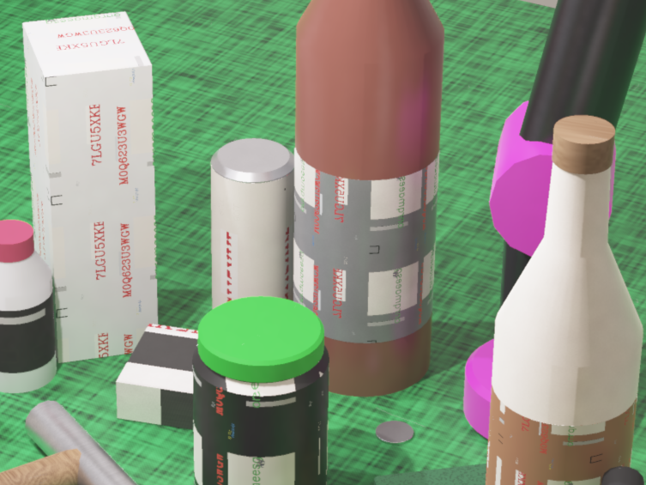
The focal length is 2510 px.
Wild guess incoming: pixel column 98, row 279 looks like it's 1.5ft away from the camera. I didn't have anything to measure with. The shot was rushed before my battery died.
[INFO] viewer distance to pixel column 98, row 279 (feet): 5.2
